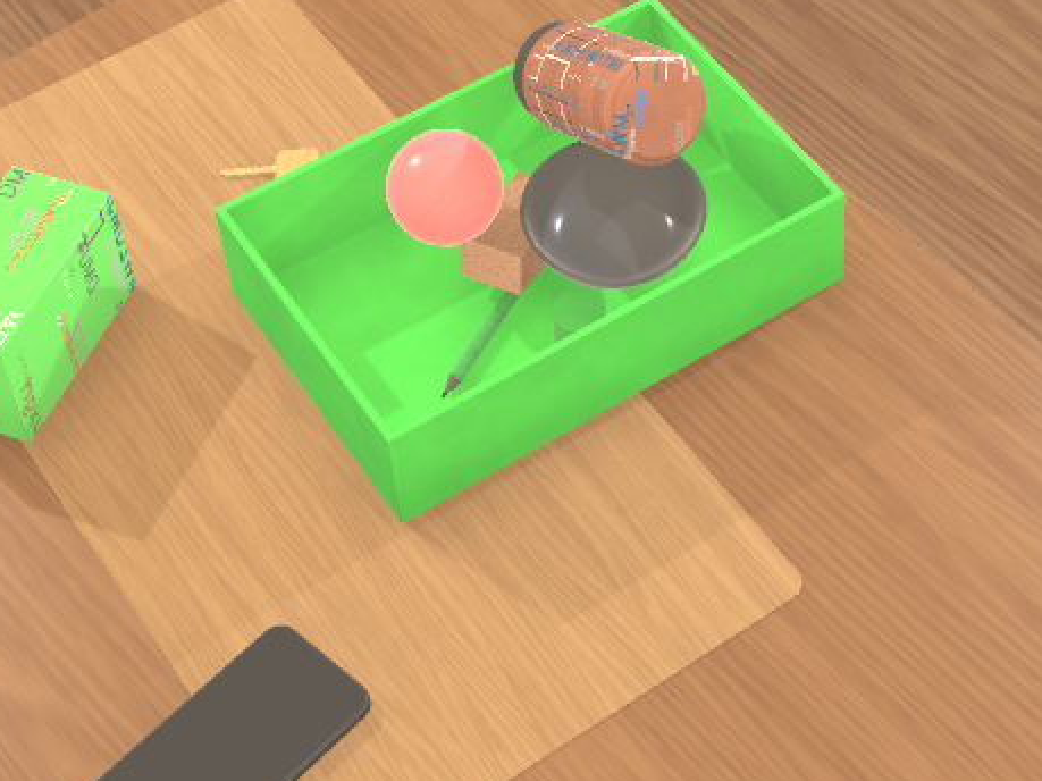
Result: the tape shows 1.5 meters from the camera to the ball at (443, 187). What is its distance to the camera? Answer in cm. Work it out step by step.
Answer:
Distance from the camera = 150.0 cm (given)
There's nothing to calculate: the depth is 150.0 cm.
